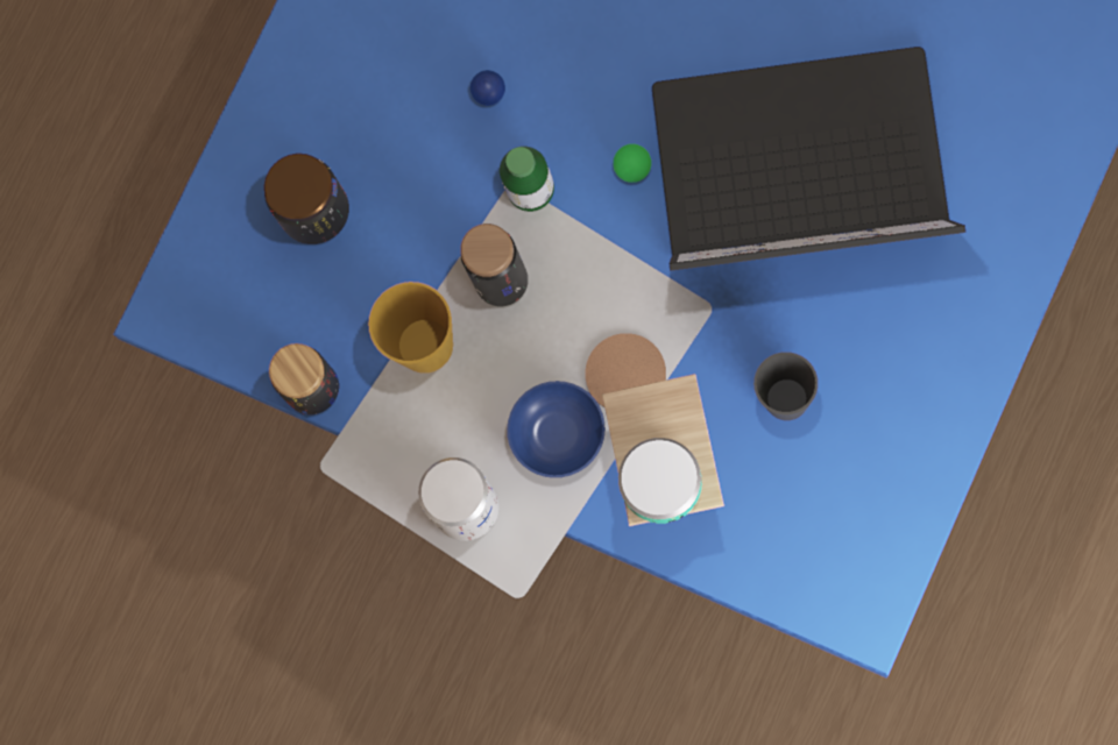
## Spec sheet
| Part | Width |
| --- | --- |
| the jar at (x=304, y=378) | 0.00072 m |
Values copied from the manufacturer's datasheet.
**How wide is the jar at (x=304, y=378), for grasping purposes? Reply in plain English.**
0.00072 m can't be right. It looks like about 0.06 m.

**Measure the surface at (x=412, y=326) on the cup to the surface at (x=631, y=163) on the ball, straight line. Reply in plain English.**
It comes to 0.3 m.

